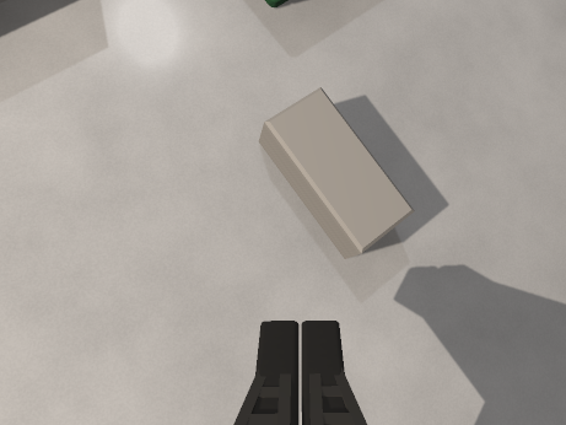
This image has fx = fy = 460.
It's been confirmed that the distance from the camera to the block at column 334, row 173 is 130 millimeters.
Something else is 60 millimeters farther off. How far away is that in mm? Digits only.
190
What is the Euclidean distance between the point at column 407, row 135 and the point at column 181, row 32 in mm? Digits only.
84
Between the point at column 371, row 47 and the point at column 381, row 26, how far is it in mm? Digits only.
10
